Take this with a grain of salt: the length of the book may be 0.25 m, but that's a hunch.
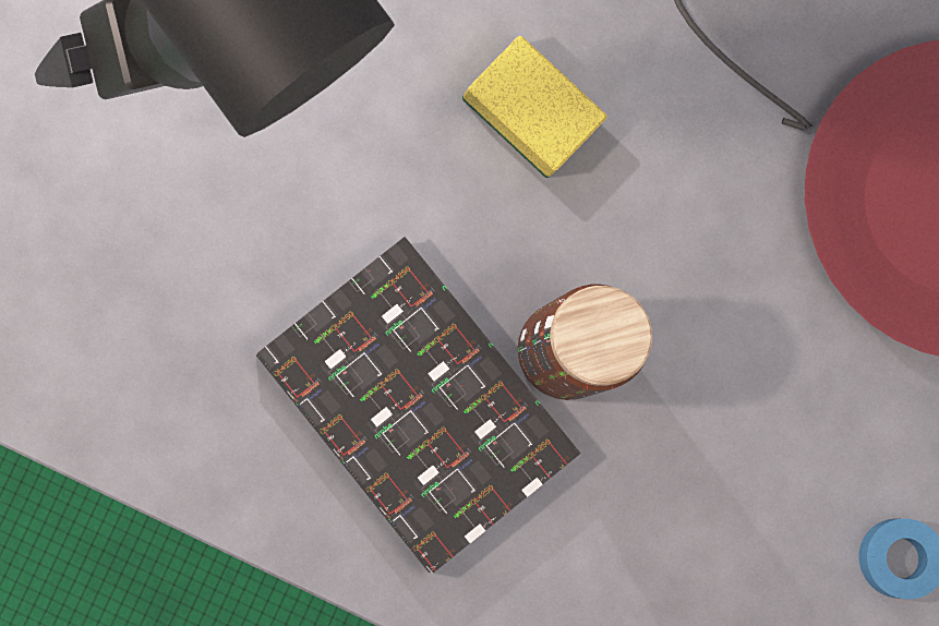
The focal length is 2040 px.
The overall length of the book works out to 0.22 m.
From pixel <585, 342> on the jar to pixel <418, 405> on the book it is 0.16 m.
